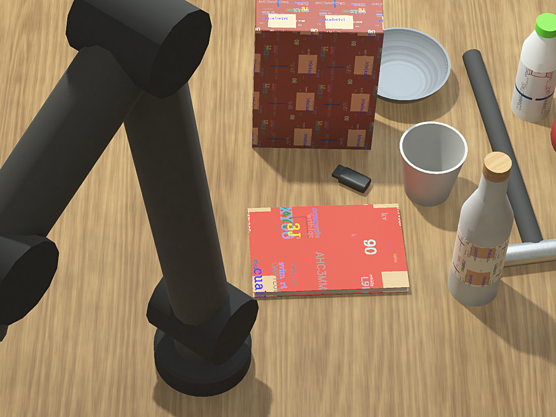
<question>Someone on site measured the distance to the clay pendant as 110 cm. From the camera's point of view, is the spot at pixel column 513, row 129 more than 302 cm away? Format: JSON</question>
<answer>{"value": false}</answer>
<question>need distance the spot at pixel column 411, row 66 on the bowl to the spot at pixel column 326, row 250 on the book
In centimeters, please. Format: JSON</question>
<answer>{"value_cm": 33}</answer>
